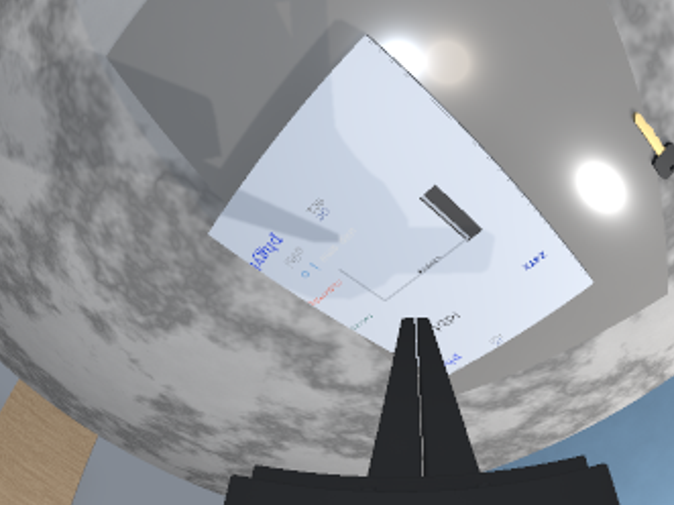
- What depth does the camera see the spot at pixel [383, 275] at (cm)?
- 19.4 cm
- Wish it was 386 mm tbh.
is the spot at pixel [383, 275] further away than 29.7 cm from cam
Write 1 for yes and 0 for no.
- 0
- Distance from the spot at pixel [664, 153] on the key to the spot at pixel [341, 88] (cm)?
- 18.2 cm
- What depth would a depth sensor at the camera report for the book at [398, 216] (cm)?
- 16.9 cm
